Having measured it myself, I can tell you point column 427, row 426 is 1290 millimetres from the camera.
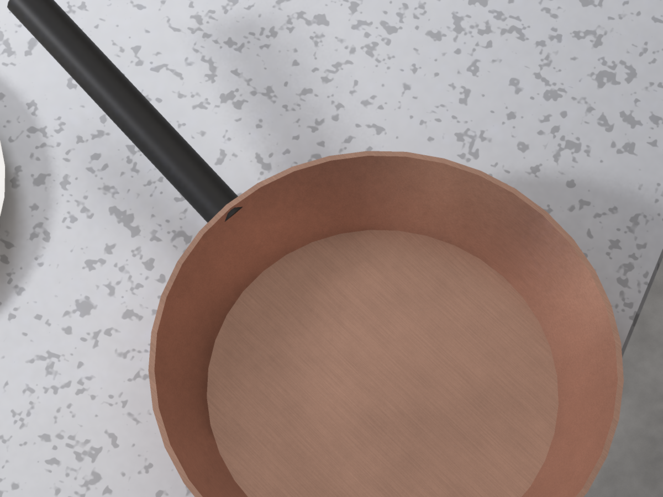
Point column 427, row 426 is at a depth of 1290 millimetres.
